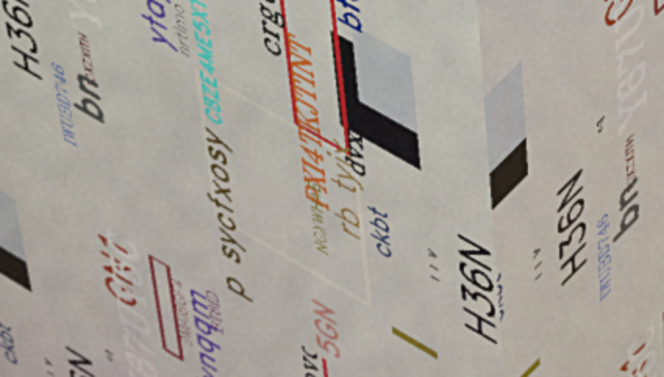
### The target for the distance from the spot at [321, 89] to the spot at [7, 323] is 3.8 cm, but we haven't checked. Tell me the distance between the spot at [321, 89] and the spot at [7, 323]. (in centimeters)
The straight-line distance between the spot at [321, 89] and the spot at [7, 323] is 15.1 cm.

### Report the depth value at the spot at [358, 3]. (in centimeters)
Along the camera's viewing axis, the spot at [358, 3] is 71 cm out.

